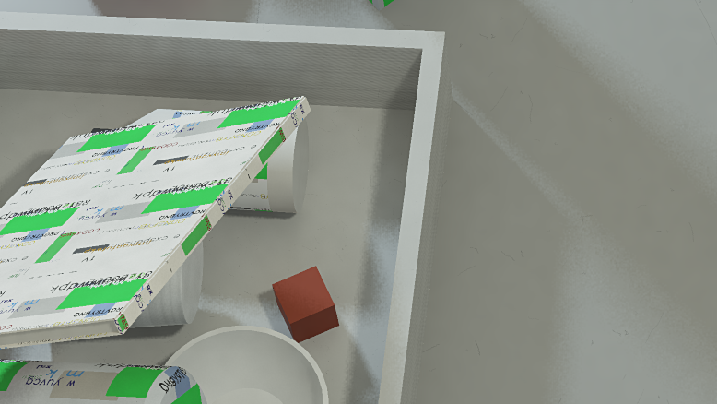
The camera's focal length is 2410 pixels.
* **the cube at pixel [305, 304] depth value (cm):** 140
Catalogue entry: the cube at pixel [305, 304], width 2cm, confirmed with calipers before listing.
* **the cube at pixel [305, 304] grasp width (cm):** 2
